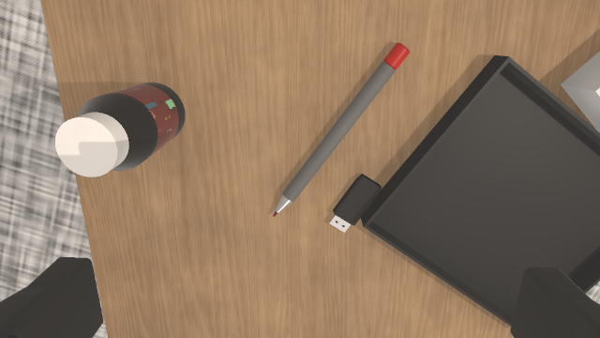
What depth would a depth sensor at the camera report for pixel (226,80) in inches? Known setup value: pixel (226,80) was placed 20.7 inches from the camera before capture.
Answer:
20.7 inches
